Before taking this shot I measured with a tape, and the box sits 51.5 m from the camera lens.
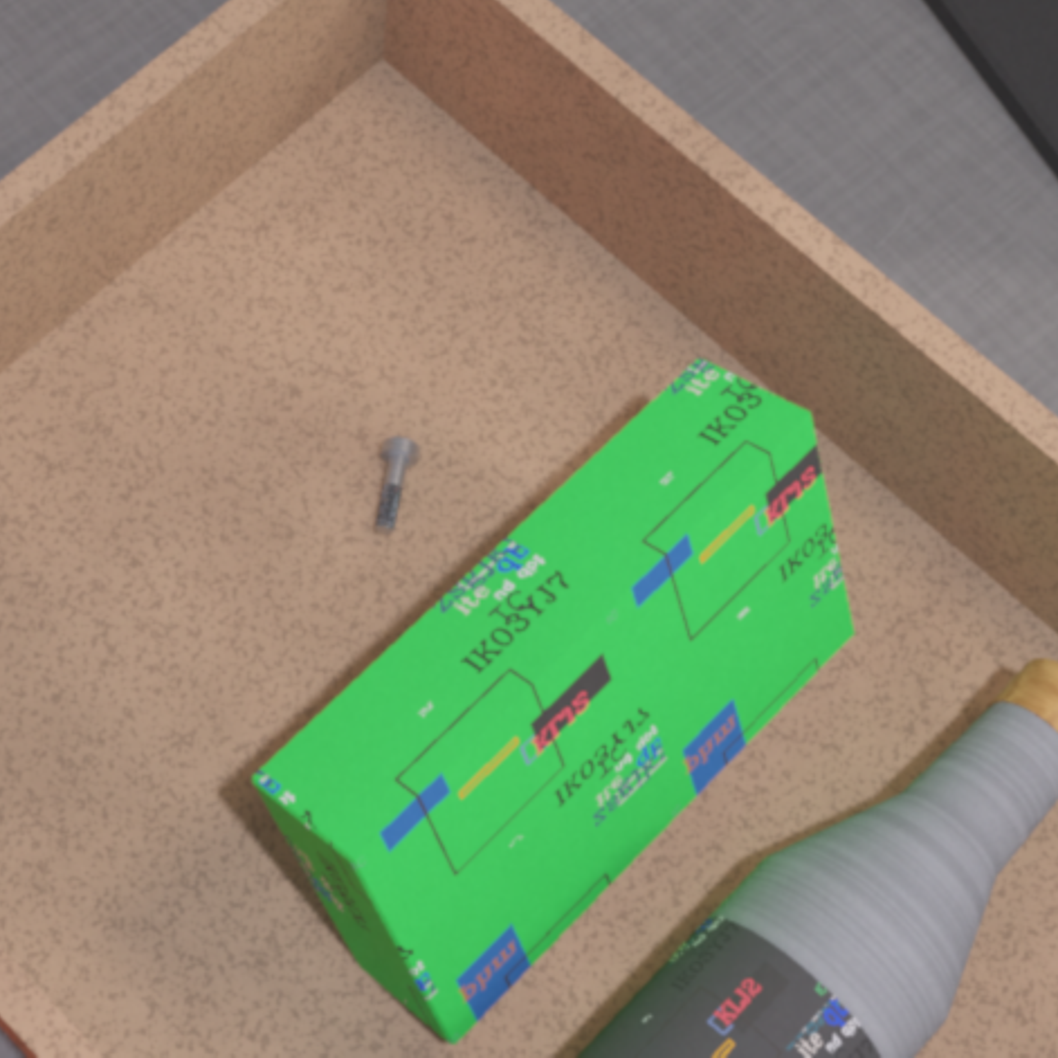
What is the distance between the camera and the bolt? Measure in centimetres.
62 centimetres
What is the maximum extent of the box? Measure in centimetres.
17.2 centimetres
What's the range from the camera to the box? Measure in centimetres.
Roughly 51.5 centimetres. The 51.5 m figure must have the wrong number or unit.
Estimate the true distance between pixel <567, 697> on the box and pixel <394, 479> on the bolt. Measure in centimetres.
12.5 centimetres
